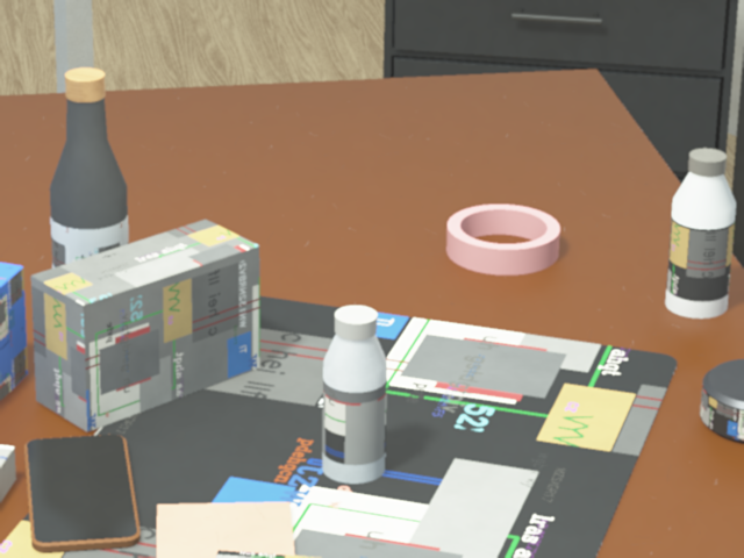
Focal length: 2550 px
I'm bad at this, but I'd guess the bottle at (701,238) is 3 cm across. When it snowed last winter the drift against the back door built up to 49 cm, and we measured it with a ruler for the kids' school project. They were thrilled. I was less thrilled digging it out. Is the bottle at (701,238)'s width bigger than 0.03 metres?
yes

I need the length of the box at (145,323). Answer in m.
Around 0.18 metres, longest side.

